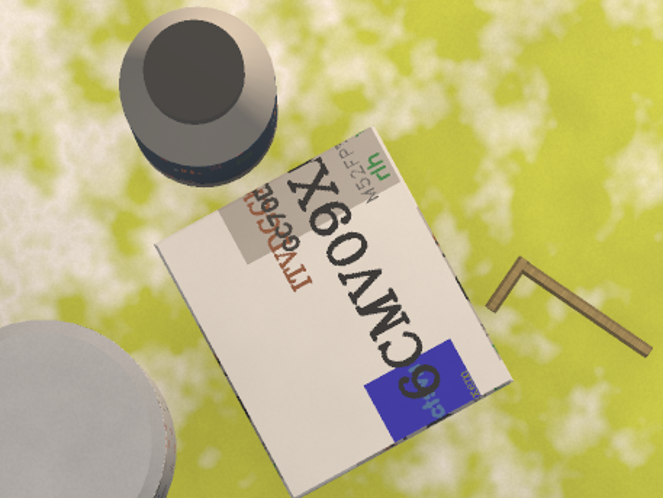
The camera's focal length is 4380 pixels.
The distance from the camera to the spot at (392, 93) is 1.43 meters.
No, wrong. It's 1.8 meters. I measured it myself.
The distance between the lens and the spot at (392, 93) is 1.8 meters.
